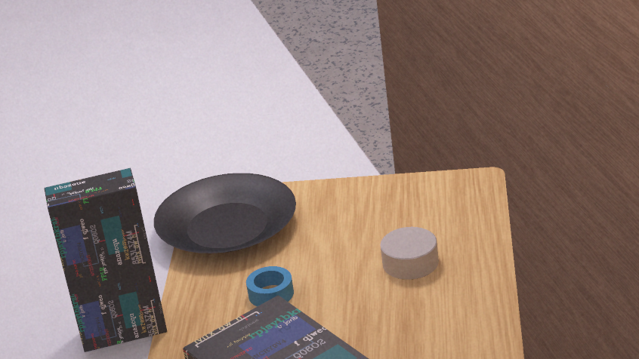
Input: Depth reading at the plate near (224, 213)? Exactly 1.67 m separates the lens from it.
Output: 1.67 m
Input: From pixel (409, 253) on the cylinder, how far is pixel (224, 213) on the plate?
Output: 0.25 m
